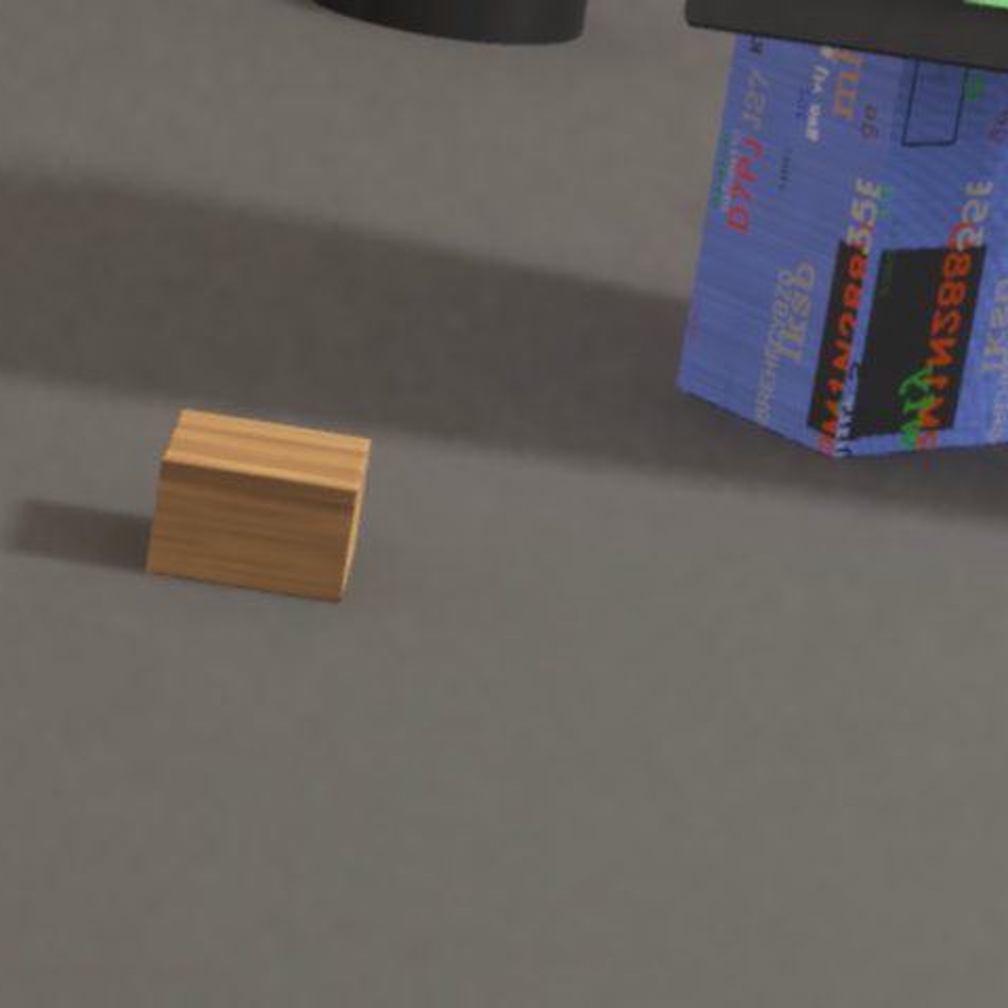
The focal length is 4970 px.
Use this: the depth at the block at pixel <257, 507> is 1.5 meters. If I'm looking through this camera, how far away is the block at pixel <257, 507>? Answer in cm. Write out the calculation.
Distance from the camera = 150.0 cm (your figure)
No estimate is needed, so the answer is 150.0 cm.
